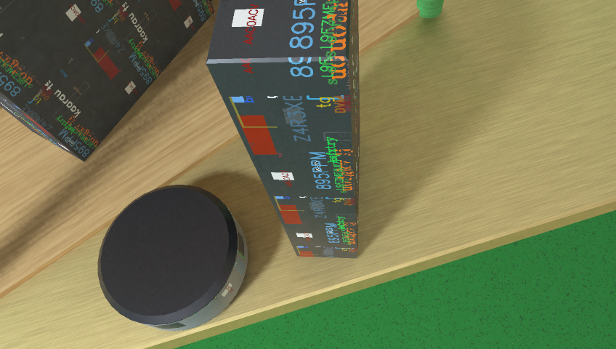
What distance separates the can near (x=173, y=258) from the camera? ~253 mm
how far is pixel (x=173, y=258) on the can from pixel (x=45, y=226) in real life ~119 mm
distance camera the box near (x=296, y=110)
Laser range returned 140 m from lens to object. Roughly 135 mm. The 140 m figure must have the wrong number or unit.
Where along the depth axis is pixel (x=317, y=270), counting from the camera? ~276 mm
